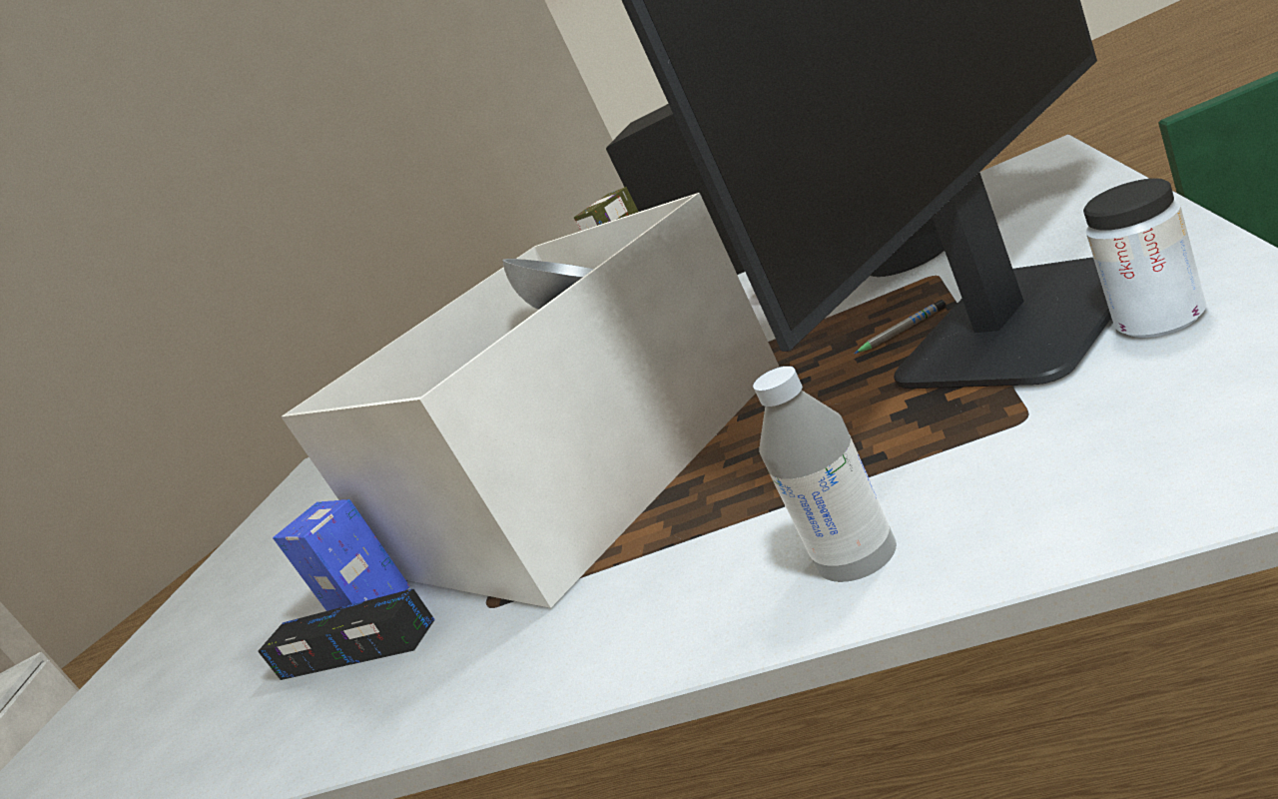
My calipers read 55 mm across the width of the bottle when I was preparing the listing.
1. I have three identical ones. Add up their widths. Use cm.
16.5 cm
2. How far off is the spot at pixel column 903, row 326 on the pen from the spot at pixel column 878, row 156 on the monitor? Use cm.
26.7 cm
